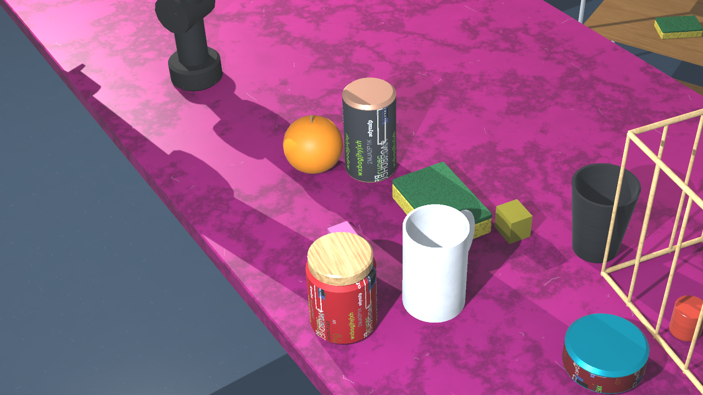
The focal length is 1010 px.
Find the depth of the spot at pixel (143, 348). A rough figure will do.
228 cm.

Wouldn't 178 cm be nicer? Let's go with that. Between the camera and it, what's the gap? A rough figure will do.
228 cm.

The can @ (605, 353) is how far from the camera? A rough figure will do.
102 cm.

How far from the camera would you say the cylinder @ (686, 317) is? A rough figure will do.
105 cm.

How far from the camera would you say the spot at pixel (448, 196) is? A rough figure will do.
122 cm.

